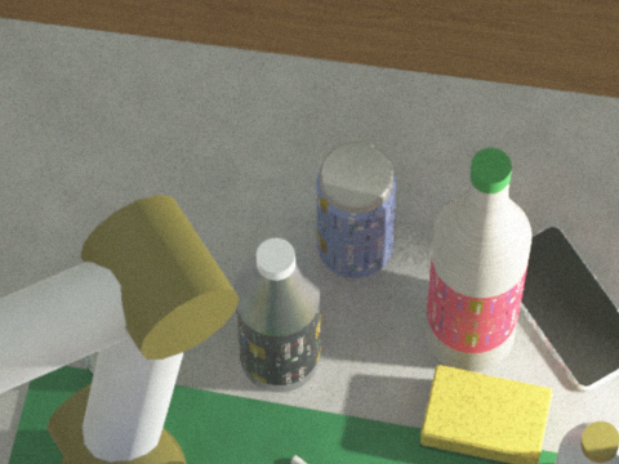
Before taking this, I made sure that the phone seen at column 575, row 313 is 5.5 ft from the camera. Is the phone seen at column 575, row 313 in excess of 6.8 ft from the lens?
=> nope
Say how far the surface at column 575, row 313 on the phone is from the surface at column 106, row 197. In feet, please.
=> 1.1 ft
